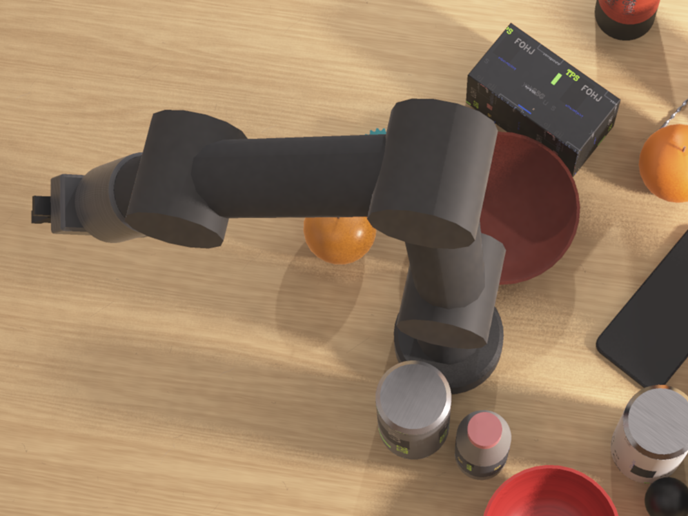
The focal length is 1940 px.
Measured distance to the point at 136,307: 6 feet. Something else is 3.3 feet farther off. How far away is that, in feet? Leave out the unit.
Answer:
9.3
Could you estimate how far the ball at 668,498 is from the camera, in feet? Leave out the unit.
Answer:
5.6
